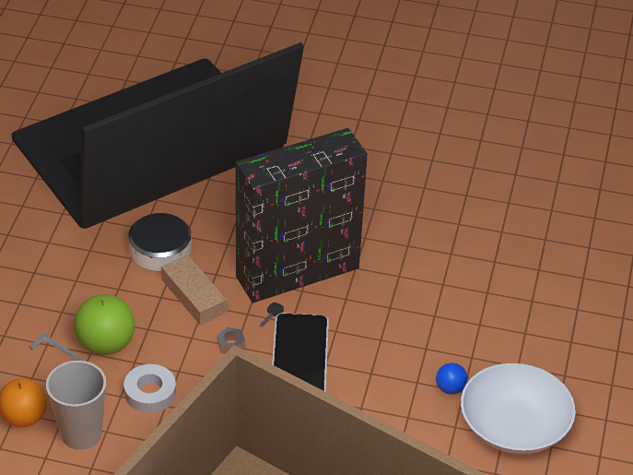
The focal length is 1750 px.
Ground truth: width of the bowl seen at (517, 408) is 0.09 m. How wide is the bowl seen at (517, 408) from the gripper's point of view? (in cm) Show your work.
Actual size: about 9.0 cm (given)
No estimate is needed, so the answer is 9.0 cm.
